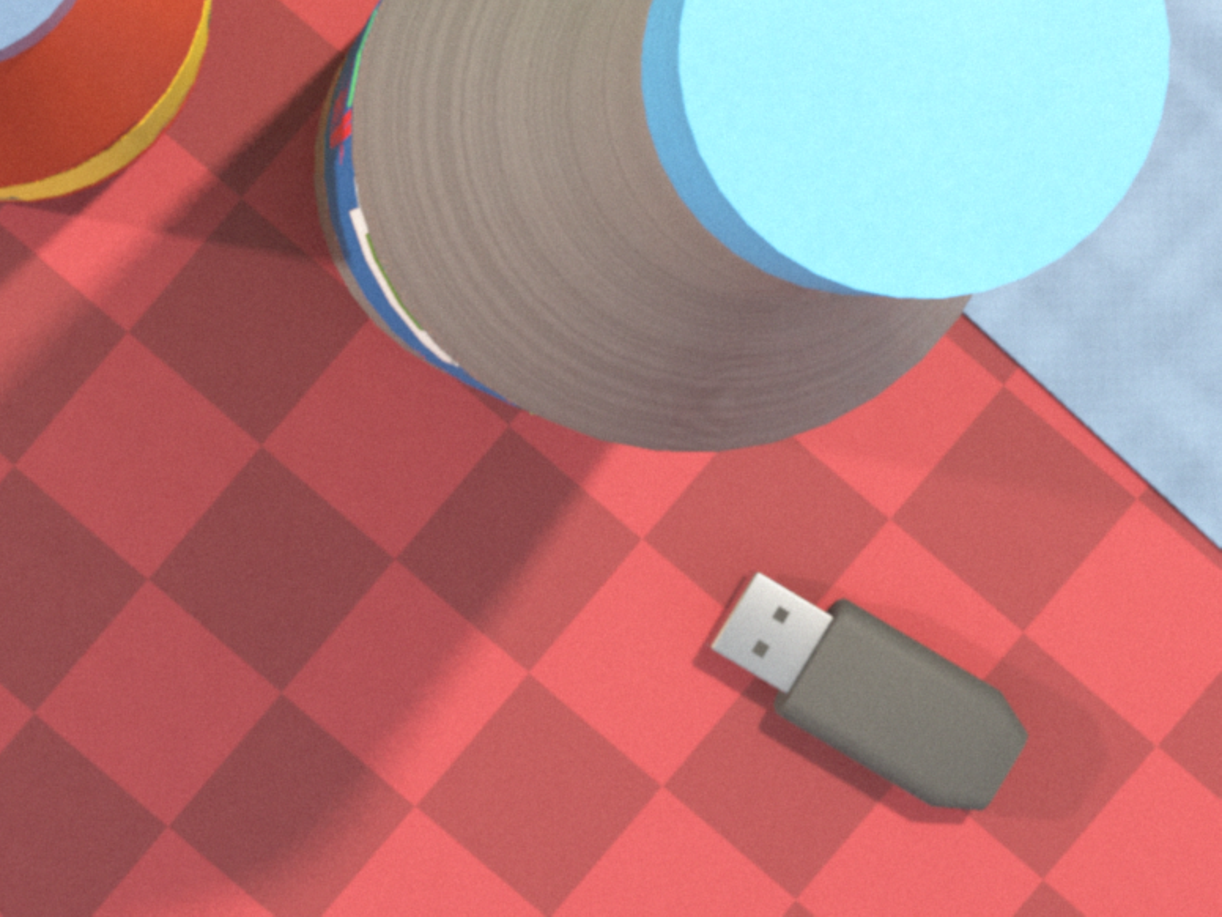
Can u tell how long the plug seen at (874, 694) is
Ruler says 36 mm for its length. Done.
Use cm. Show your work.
Actual size ≈ 3.6 cm (from the question)
So the length is 3.6 cm.
